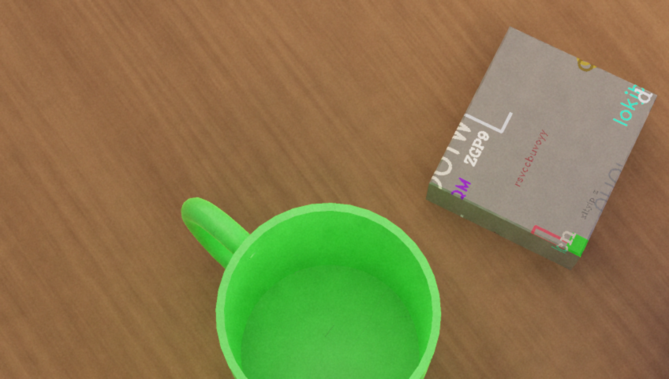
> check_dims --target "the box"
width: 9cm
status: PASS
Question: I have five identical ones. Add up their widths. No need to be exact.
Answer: It works out to 45cm.

